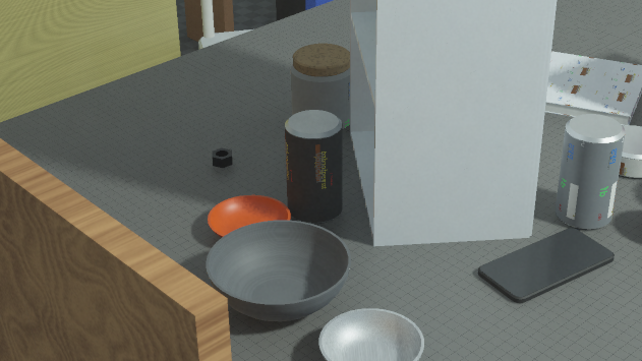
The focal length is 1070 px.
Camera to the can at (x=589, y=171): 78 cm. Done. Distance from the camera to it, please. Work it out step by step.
Depth ≈ 78.0 cm, as given
Answer: 78.0 cm
